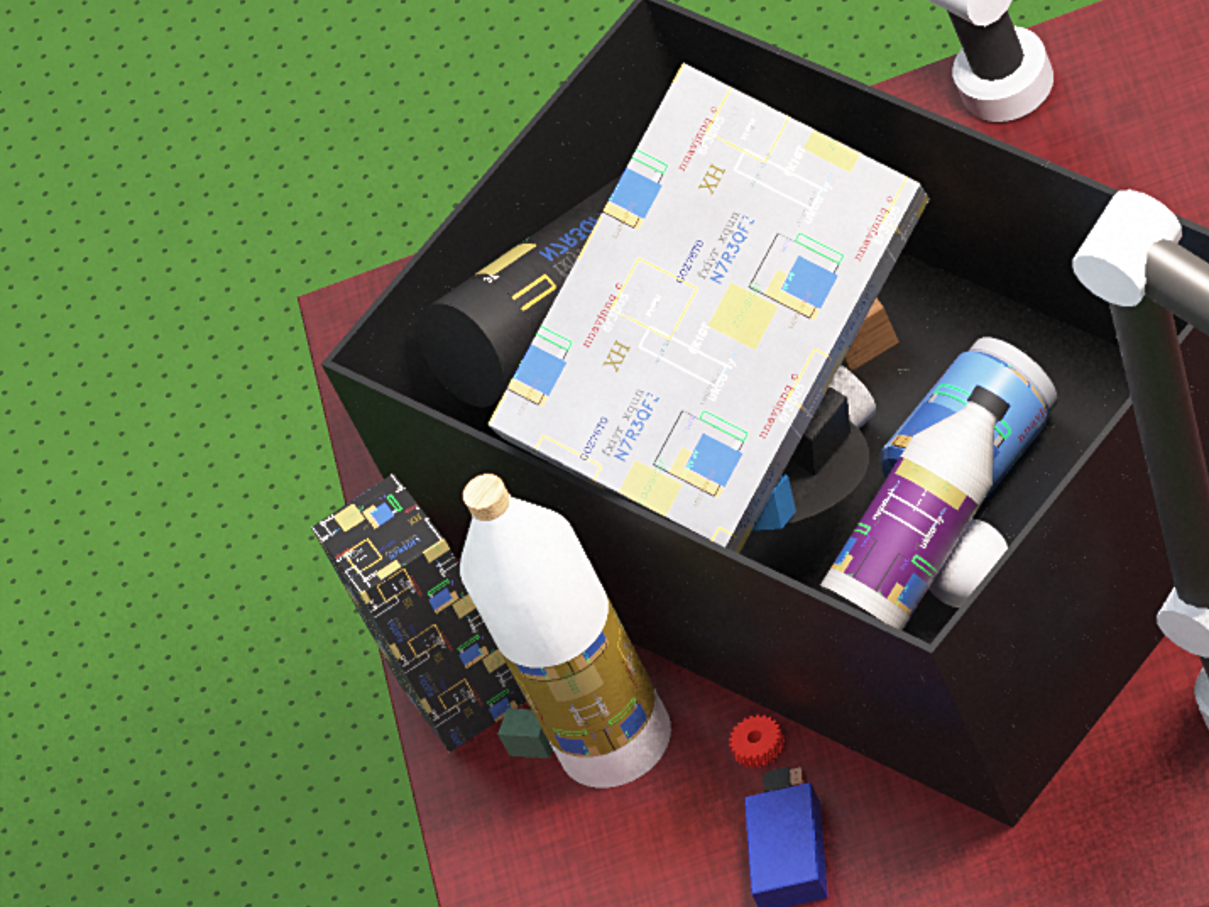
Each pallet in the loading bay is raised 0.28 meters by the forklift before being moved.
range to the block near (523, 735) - 5.44 meters
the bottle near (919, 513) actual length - 0.19 meters
